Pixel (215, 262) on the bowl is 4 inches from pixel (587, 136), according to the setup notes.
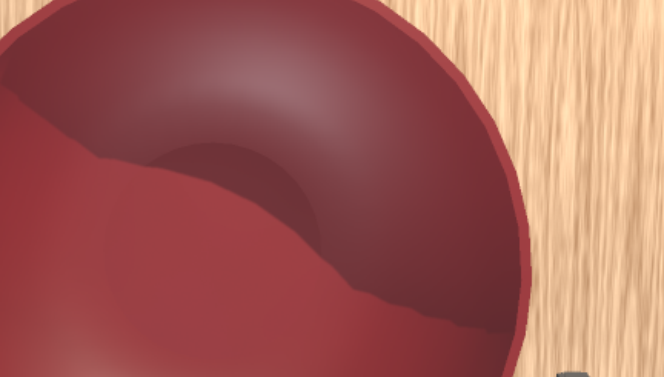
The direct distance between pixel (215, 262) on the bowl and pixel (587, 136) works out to 4 inches.
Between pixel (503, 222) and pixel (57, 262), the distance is 4.3 inches.
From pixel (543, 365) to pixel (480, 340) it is 1.7 inches.
